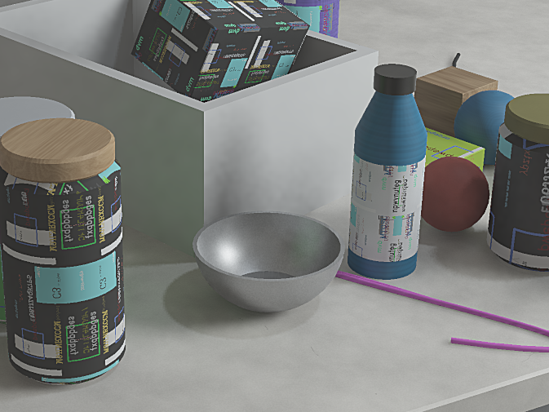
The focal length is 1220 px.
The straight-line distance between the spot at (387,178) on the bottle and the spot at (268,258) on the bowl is 4 inches.
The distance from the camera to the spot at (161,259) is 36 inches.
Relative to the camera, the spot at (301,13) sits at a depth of 45 inches.
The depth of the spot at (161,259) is 36 inches.
